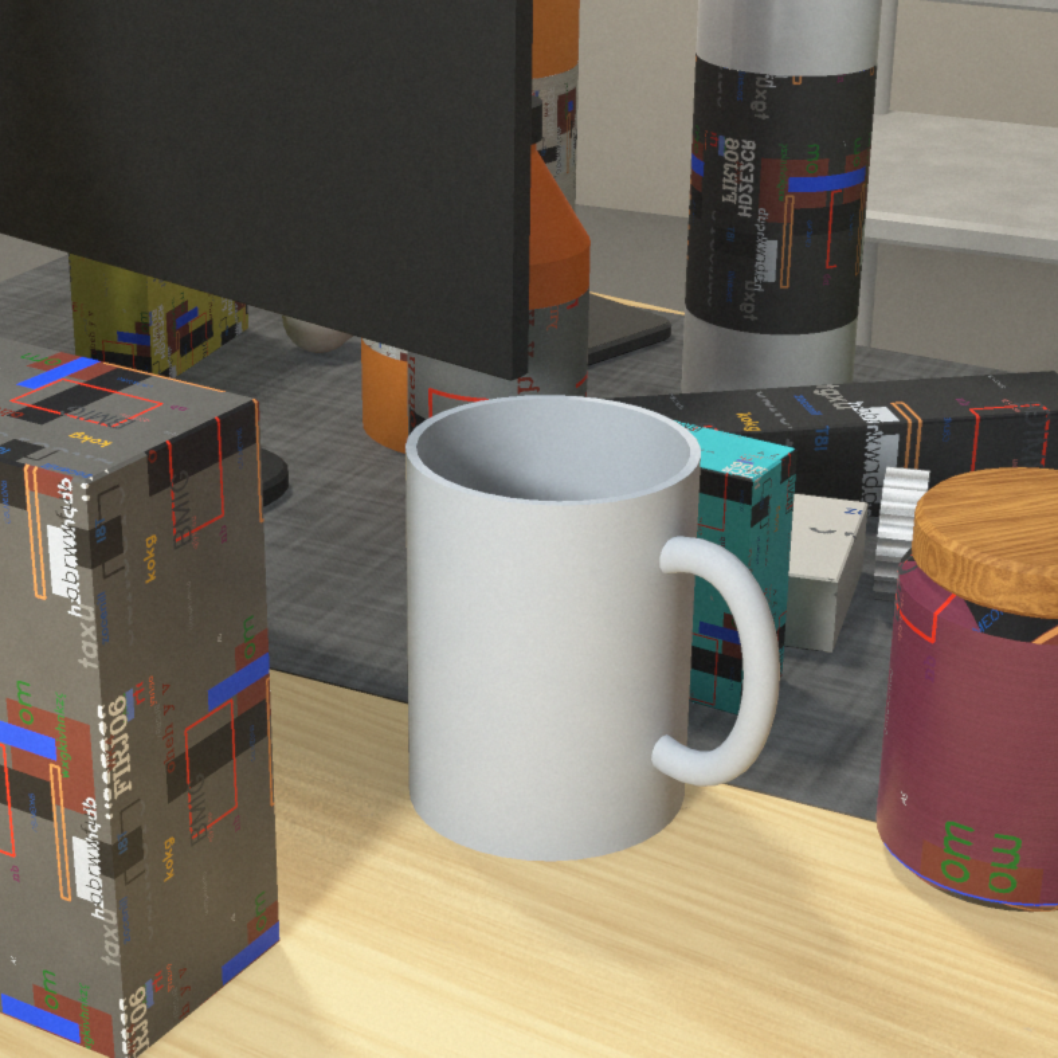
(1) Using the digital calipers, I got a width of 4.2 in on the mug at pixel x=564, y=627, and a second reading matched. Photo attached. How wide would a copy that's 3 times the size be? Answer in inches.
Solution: 12.6 in.
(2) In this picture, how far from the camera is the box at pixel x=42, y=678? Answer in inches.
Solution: 20.3 in.
